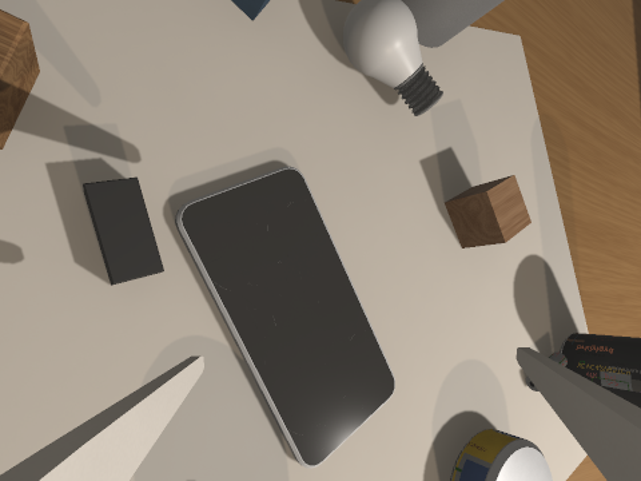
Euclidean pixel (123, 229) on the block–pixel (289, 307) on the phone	9 centimetres
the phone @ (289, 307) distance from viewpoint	21.6 centimetres
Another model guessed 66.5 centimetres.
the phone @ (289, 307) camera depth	21.6 centimetres
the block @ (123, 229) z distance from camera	17.5 centimetres
